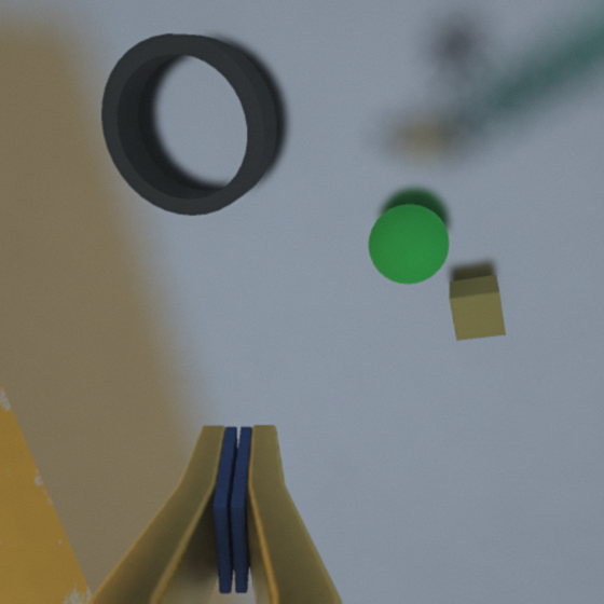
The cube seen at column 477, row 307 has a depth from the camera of 30.6 cm.
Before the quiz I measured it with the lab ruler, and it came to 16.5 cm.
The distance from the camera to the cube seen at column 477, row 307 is 16.5 cm.
